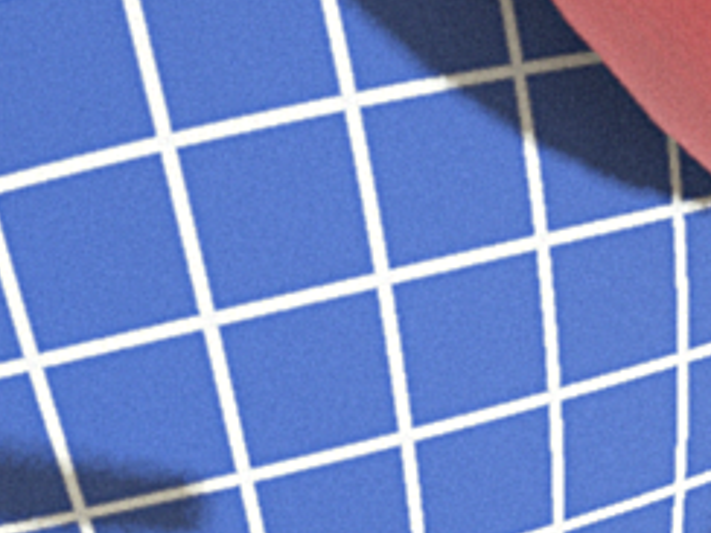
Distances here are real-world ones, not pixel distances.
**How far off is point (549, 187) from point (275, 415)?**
2 in

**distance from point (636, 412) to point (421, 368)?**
2 in

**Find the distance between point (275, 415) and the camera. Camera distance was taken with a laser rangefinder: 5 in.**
5 in

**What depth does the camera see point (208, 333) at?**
5 in

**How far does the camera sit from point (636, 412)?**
6 in

